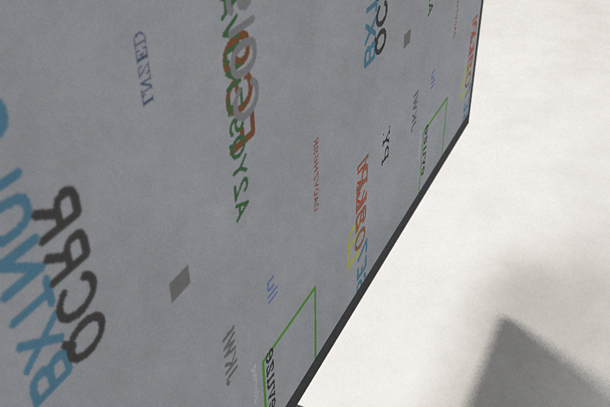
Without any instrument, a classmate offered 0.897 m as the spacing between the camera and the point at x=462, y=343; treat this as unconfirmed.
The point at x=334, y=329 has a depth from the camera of 0.337 m.
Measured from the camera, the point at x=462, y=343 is 0.527 m away.
